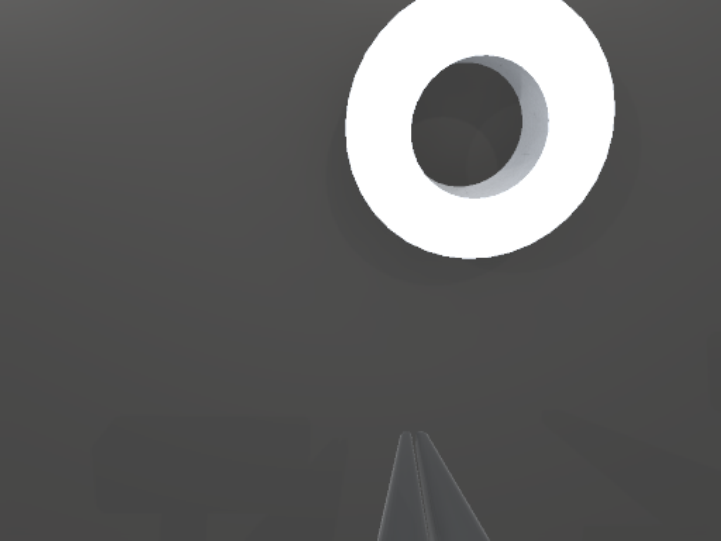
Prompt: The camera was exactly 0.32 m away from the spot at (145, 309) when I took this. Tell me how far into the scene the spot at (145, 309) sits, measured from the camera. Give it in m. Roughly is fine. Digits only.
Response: 0.32

